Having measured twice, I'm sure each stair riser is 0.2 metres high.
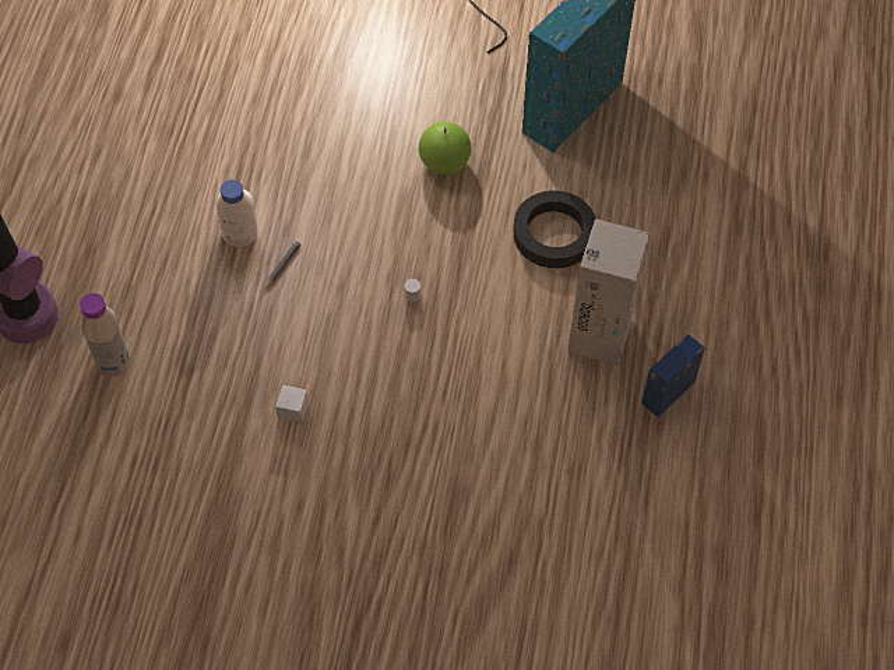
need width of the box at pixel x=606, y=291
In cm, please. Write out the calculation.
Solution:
Depth ≈ 185.0 cm
Endpoints: (577, 286), (636, 298)
Span in pixels = √((636 - 577)² + (298 - 286)²) = 60 px
Focal length ≈ 1530 px
Actual span = depth × span in pixels / focal length = 185.0 × 60 / 1530 = 7.3 cm
